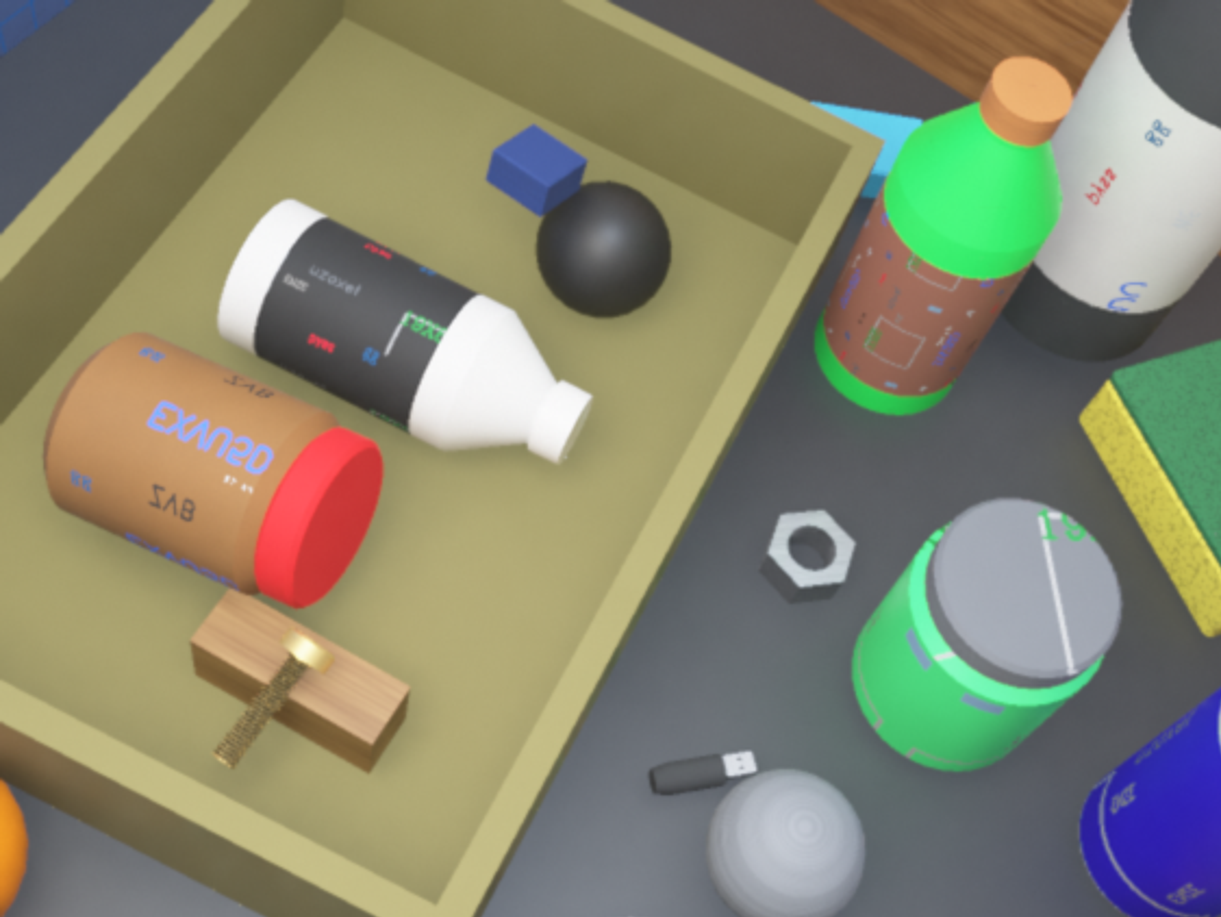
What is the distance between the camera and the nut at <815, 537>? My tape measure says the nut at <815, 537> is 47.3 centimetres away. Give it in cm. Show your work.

Distance from the camera = 47.3 cm (as stated)
There's nothing to calculate: the depth is 47.3 cm.
